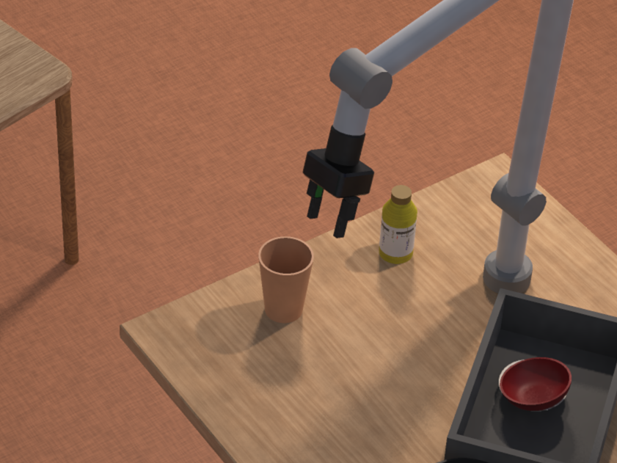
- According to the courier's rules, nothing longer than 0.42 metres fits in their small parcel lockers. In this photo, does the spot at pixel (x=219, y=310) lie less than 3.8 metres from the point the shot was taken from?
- yes
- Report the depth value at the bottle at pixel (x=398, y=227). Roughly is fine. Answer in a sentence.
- I'd say 3.1 metres.
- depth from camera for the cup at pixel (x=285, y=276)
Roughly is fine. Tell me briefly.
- About 3 metres.
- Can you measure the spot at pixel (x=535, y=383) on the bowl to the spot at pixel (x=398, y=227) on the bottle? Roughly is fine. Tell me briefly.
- Somewhere around 0.3 metres.
